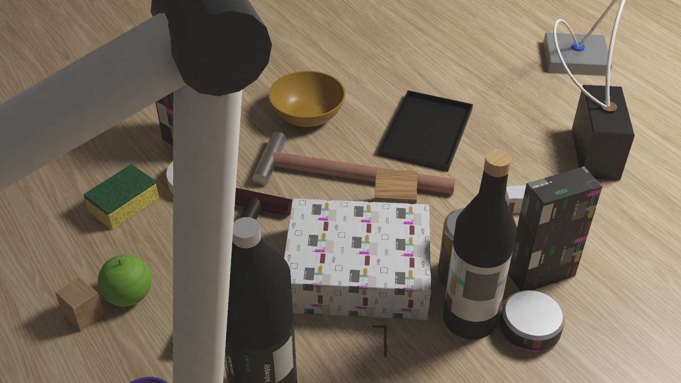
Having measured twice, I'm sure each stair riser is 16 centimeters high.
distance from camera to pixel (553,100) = 153 centimeters.
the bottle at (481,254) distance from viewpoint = 102.6 centimeters.
